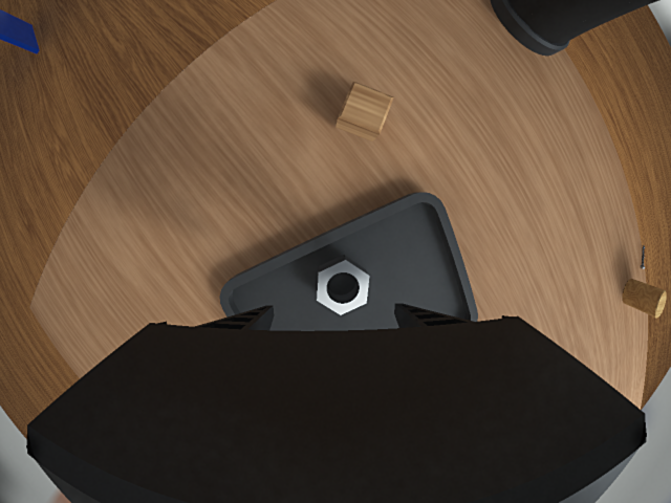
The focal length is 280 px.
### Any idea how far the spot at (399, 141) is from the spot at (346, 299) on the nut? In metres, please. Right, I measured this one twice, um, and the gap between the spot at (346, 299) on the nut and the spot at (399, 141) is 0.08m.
0.08

